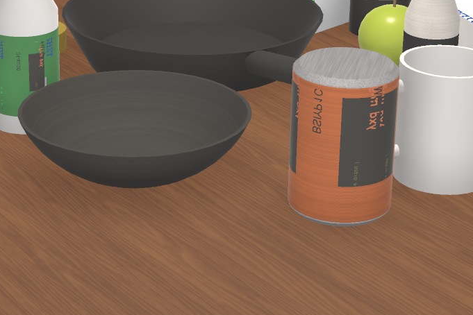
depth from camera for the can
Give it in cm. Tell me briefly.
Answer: About 94.8 centimetres.
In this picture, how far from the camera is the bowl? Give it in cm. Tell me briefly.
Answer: About 111.6 centimetres.
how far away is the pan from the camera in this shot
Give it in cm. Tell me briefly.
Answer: Estimated at 136.9 centimetres.
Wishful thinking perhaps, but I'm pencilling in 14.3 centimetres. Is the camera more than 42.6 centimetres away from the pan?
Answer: yes
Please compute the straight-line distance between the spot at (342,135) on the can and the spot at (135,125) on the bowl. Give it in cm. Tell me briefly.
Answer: ~22.6 centimetres
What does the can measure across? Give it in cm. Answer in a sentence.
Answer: It's about 7.2 centimetres across.
